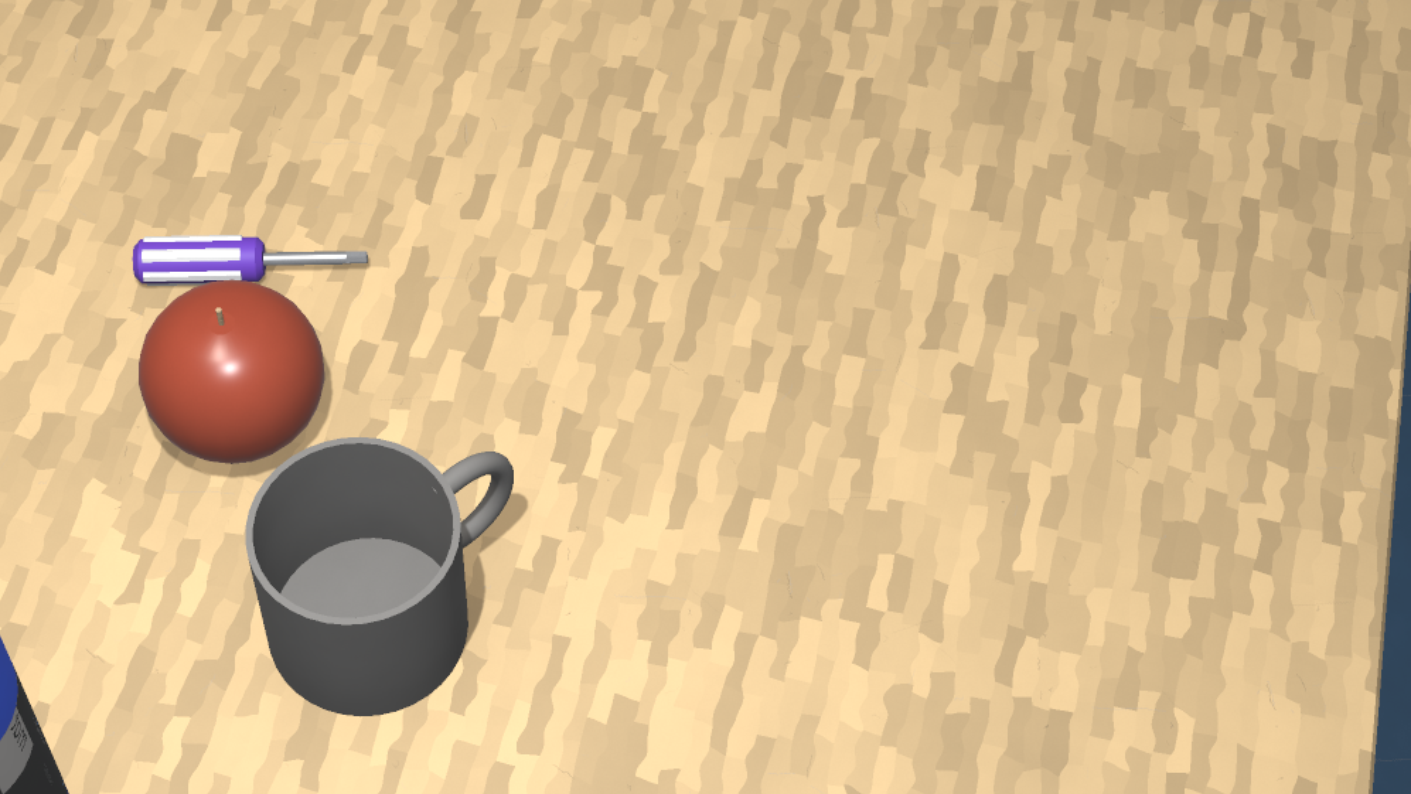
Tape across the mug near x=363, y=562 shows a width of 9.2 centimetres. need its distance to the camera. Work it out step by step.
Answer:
True size = 9.2 cm (given)
Edge pixels: (250, 564), (465, 588)
Apparent size = √((465 - 250)² + (588 - 564)²) = 216 px
Focal length ≈ 2350 px
Depth = focal length × true size / apparent size = 2350 × 9.2 / 216 = 100.1 cm
